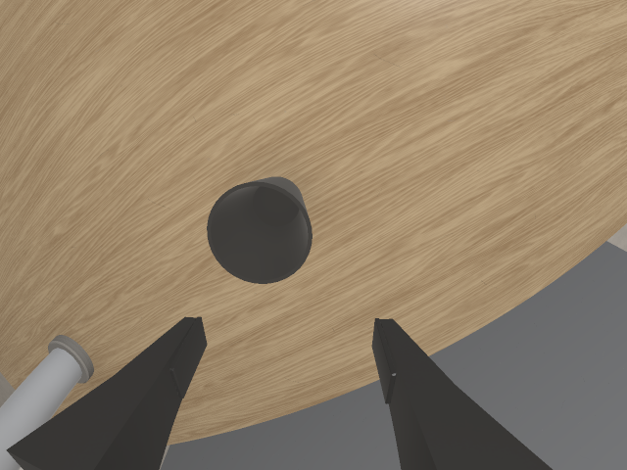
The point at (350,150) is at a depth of 30 centimetres.
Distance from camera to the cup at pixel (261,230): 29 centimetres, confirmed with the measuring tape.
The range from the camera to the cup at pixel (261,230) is 29 centimetres.
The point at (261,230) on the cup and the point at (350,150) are 11 centimetres apart.
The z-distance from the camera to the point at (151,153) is 29 centimetres.
